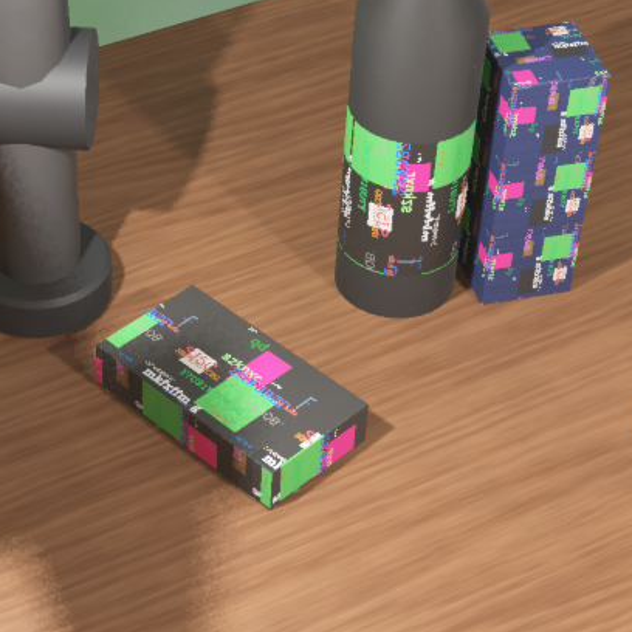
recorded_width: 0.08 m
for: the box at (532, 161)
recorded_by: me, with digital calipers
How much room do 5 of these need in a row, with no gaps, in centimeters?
It works out to 40 cm.
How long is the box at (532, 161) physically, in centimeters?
It's 19 cm long.
